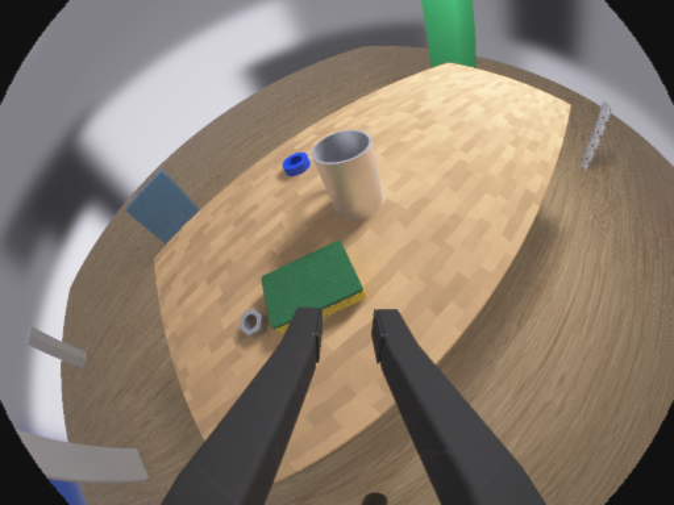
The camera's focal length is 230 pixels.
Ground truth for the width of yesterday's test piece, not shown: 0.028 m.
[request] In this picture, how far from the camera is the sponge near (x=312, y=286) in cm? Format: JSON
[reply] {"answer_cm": 25.5}
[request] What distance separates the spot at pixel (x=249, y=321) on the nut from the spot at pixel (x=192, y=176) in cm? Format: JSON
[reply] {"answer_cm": 253.1}
